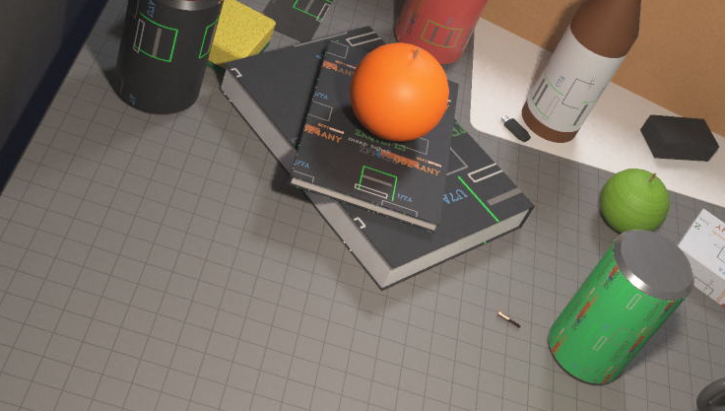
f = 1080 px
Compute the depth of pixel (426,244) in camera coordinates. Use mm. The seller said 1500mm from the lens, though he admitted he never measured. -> 864mm
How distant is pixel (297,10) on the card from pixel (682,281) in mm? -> 474mm
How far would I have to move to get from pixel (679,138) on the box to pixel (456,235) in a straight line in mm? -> 320mm
